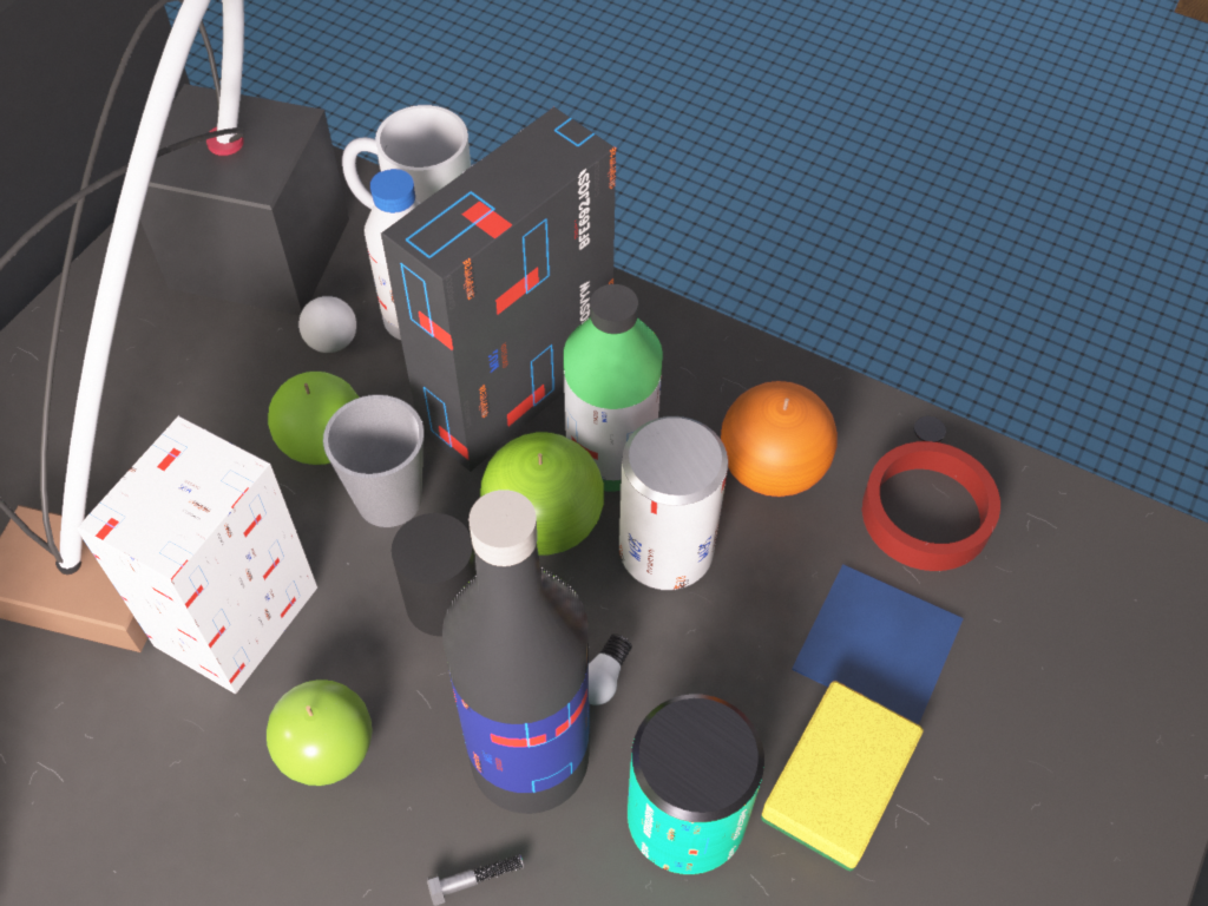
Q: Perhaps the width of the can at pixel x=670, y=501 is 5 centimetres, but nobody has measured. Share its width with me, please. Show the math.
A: Depth ~ 83.3 cm
Edge pixels: (620, 501), (720, 504)
Apparent size = sqrt((720 - 620)**2 + (504 - 501)**2) = 100 px
Focal length ~ 1320 px
Actual size = depth * apparent size / focal length = 83.3 * 100 / 1320 = 6.3 cm
